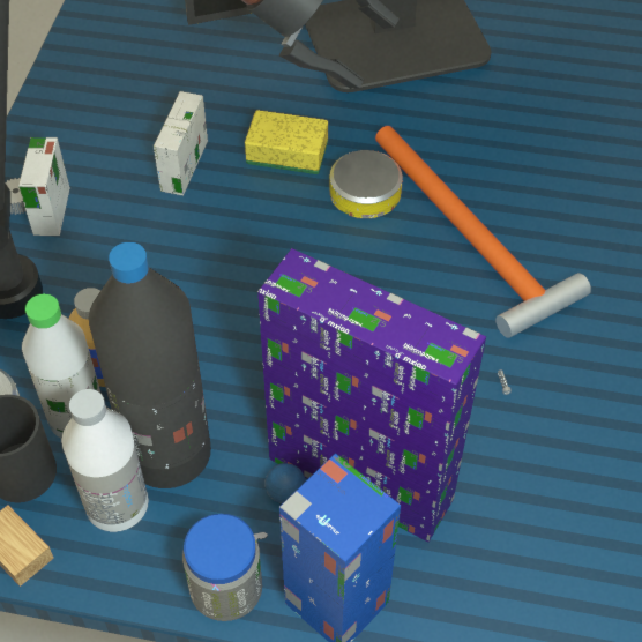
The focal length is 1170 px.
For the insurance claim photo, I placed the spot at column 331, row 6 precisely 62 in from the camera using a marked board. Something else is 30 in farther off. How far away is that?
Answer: That would be 92 in.
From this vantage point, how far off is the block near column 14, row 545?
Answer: The block near column 14, row 545 sits 42.9 in from the camera.
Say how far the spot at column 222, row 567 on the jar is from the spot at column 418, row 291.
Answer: Measured point to point, the spot at column 222, row 567 on the jar and the spot at column 418, row 291 are 17 in apart.
